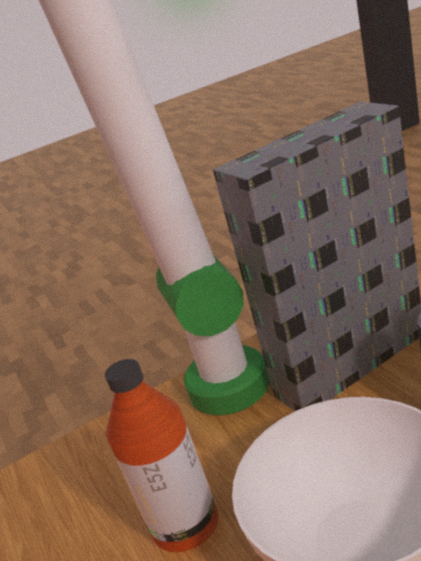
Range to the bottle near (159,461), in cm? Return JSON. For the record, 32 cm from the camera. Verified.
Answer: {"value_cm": 32}
